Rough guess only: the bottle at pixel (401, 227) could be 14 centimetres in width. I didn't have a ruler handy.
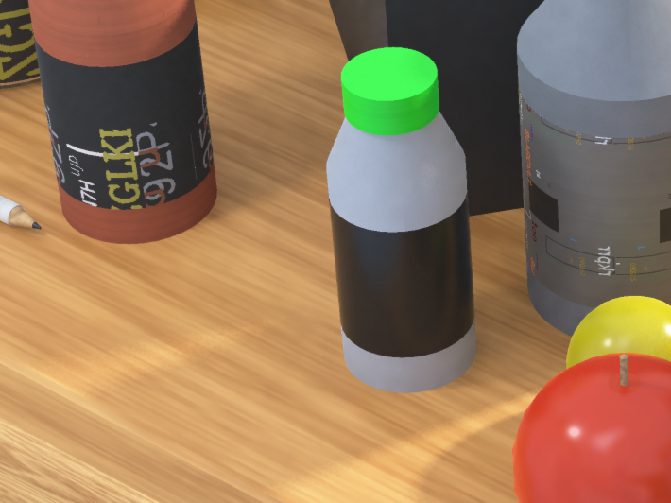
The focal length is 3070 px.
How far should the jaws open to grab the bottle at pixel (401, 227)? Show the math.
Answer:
Depth ≈ 98.1 cm
Endpoints: (332, 226), (468, 214)
Apparent span = √((468 - 332)² + (226 - 214)²) = 137 px
Physical span = depth × apparent span / focal length = 98.1 × 137 / 3070 = 4.4 cm
